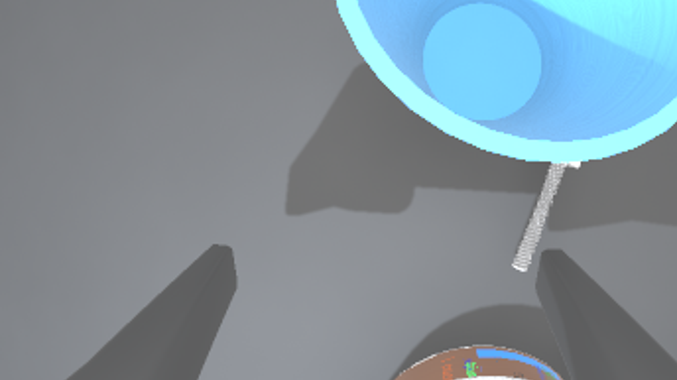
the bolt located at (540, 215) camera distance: 15.5 cm
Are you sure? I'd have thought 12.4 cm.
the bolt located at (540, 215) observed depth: 15.5 cm
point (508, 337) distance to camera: 16.9 cm
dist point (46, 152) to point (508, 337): 21.5 cm
